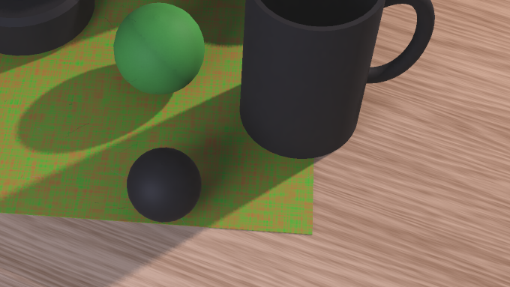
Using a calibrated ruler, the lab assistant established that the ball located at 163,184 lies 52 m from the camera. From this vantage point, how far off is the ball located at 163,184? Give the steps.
52 m can't be right, so I'll go by the picture.
Physical size ≈ 4.1 cm
Edge pixels: (138, 158), (189, 210)
Apparent size = √((189 - 138)² + (210 - 158)²) = 73 px
Focal length ≈ 930 px
Distance = focal length · physical size / apparent size = 930 · 4.1 / 73 = 52.2 cm
